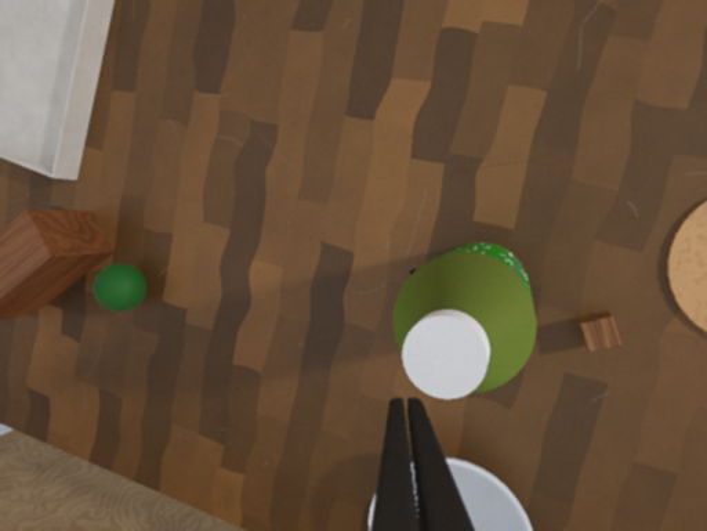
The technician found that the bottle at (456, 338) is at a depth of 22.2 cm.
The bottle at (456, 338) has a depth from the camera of 22.2 cm.
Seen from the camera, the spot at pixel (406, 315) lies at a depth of 28.1 cm.
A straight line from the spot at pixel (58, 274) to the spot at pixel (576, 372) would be 54.4 cm long.
